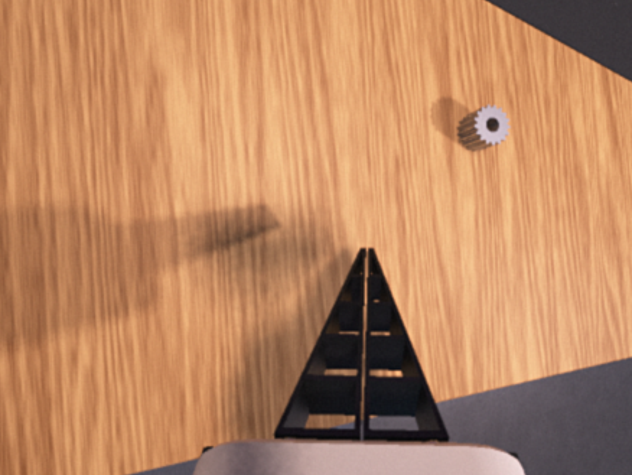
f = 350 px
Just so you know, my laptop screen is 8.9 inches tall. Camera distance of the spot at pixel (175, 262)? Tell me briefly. It's 8.2 inches away.
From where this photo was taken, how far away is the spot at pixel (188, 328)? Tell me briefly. It's about 8.3 inches away.
